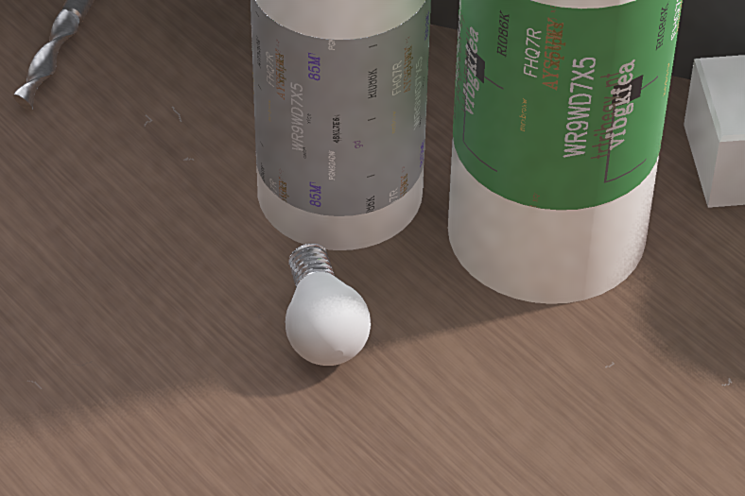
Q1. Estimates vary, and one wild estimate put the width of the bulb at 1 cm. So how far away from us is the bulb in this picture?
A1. 66 cm

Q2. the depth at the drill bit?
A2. 75 cm

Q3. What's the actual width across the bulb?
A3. 2 cm

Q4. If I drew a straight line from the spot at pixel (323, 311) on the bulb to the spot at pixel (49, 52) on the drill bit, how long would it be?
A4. 16 cm

